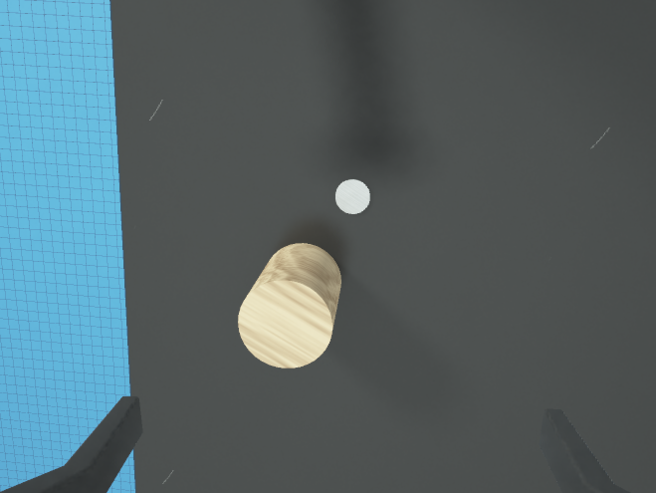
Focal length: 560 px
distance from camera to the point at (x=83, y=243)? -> 1312 millimeters
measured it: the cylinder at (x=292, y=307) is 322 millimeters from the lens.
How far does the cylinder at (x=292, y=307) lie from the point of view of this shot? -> 322 millimeters
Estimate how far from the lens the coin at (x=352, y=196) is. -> 379 millimeters
